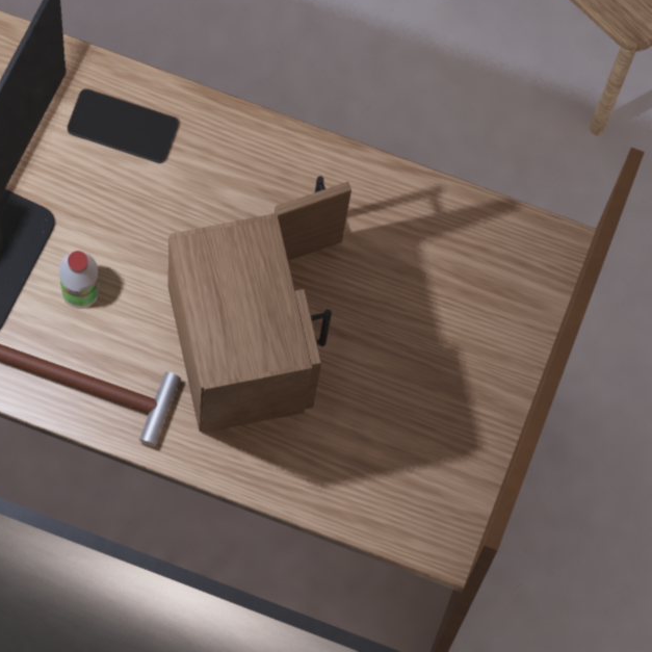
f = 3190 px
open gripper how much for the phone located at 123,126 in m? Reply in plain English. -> My estimate is 0.08 metres.
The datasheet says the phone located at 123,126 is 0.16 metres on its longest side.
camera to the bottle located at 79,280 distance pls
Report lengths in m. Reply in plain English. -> Depth: 4.7 metres.
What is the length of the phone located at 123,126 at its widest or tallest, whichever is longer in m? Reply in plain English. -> 0.16 metres end to end.
